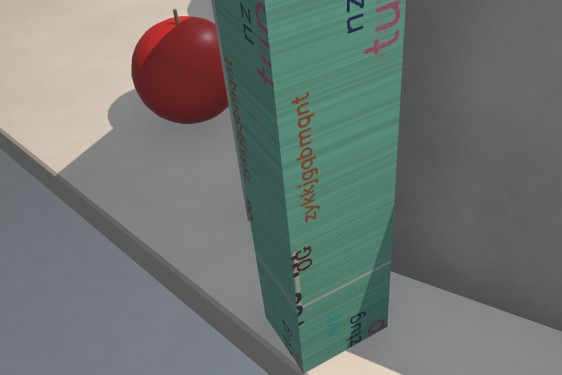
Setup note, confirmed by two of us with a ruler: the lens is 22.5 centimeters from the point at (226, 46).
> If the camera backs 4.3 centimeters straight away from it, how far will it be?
26.8 centimeters
